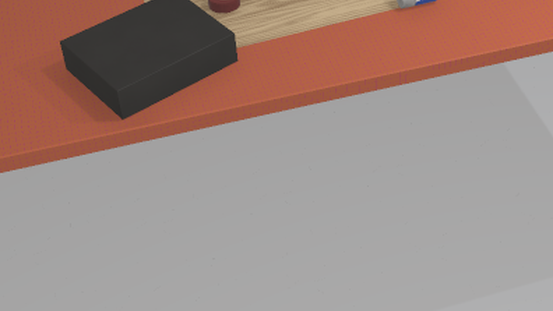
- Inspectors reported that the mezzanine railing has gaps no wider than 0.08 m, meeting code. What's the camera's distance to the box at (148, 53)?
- 1.58 m
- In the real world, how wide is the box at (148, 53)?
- 0.21 m
